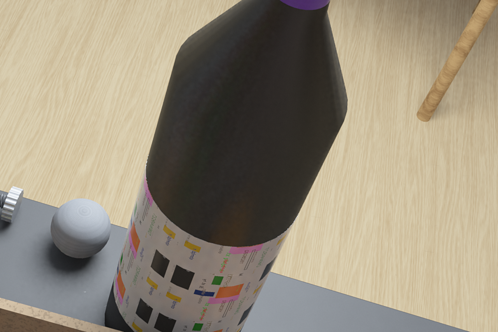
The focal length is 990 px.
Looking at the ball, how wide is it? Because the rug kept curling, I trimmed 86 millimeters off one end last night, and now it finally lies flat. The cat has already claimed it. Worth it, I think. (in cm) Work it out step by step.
Distance from the camera ≈ 65.3 cm
Edges: (59, 249), (102, 206)
Span in the image = √((102 − 59)² + (249 − 206)²) = 61 px
Actual span = distance from the camera × span in the image / focal length = 65.3 × 61 / 990 = 4.0 cm
